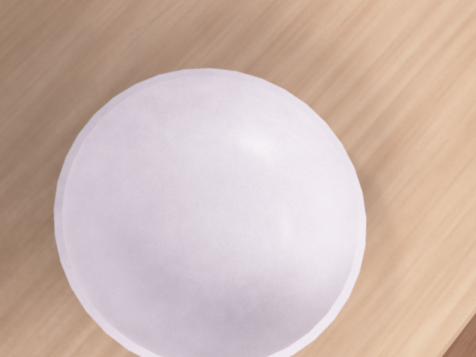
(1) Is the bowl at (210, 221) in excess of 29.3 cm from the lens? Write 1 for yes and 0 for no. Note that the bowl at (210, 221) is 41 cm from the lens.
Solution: 1
